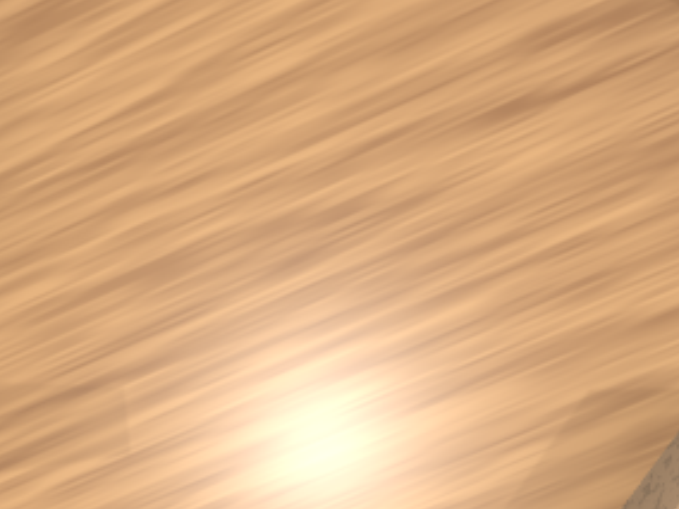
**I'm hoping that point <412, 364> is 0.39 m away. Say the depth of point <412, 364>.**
0.241 m

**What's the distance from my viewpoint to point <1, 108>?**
0.249 m

